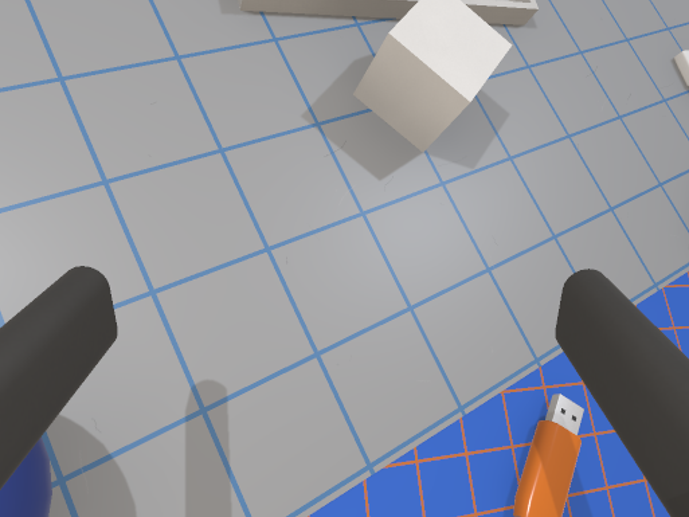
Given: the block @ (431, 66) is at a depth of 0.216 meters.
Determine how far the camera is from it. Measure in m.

0.216 meters

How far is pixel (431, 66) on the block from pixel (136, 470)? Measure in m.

0.185 meters

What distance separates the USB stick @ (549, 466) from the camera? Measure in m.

0.215 meters

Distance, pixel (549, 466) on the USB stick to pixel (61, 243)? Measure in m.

0.206 meters

